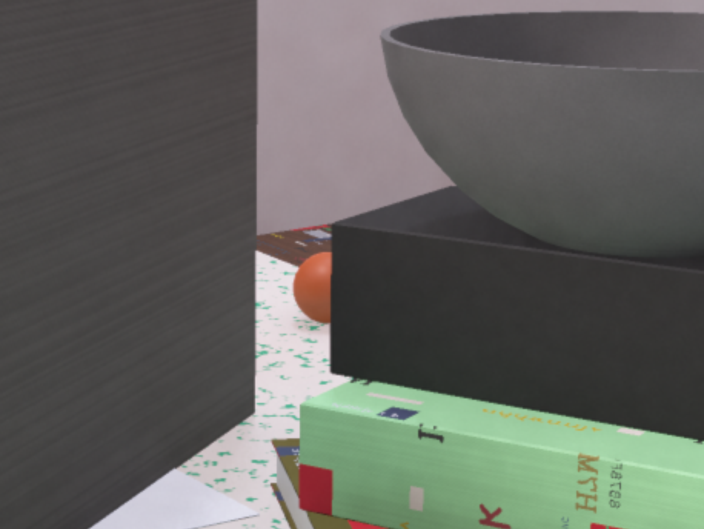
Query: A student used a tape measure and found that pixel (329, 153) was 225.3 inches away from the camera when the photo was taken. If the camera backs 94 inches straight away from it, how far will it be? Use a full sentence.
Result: Going by the figure you gave, it's 319.3 inches.
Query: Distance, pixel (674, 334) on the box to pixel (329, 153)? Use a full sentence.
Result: Measured in 3D, the distance from pixel (674, 334) on the box to pixel (329, 153) is 195.9 inches.
